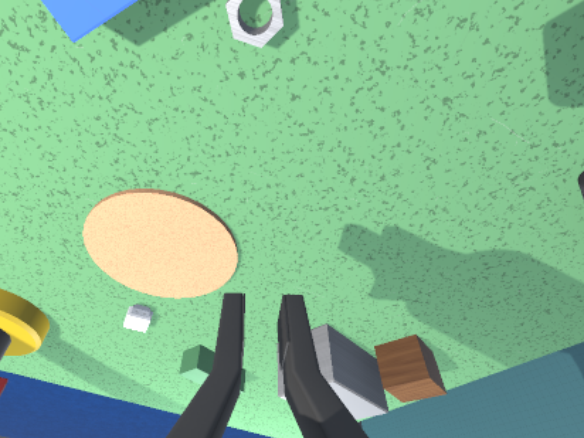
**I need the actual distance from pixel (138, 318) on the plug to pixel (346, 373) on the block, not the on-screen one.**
173 mm

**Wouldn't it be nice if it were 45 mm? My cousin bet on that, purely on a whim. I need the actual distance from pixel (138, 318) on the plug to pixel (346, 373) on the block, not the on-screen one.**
173 mm

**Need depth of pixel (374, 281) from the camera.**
255 mm

